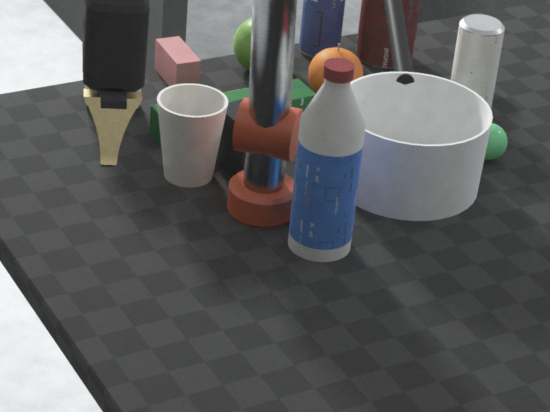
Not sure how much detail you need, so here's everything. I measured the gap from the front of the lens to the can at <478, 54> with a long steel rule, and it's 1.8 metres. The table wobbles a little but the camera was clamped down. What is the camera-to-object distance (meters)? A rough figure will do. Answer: 1.8 metres
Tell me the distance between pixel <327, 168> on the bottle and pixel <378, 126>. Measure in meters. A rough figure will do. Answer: About 0.3 metres
